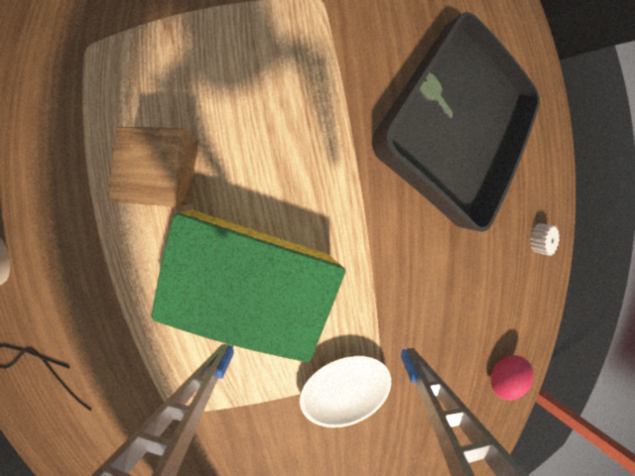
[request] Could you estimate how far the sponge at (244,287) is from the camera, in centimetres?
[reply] 16.3
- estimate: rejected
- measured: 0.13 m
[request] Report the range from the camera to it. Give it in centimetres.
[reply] 13
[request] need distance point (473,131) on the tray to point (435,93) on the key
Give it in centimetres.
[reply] 4.2
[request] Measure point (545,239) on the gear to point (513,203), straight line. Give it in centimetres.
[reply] 4.7
